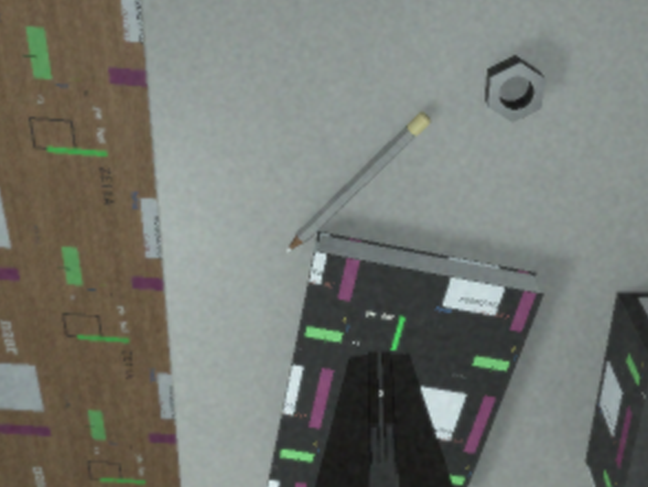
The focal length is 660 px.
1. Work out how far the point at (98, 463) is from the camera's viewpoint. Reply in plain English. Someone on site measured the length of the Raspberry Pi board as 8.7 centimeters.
The range from the camera to the point at (98, 463) is 153.9 centimeters.
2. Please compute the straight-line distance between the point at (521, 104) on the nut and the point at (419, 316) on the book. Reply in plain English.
A string stretched from the point at (521, 104) on the nut to the point at (419, 316) on the book would measure 15.9 centimeters.
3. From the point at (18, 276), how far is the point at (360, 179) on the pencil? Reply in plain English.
The distance from the point at (360, 179) on the pencil to the point at (18, 276) is 104.7 centimeters.
